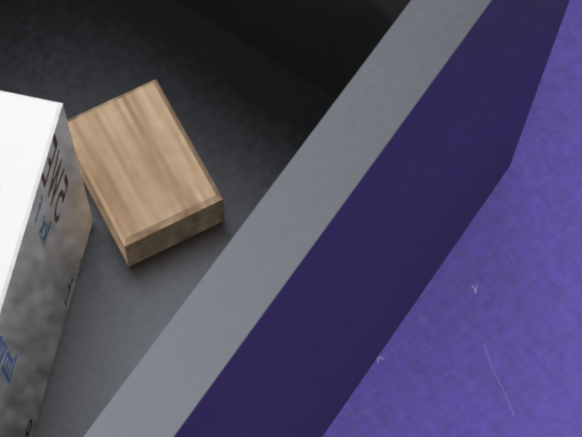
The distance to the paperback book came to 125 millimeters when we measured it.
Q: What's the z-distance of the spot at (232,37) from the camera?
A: 460 millimeters
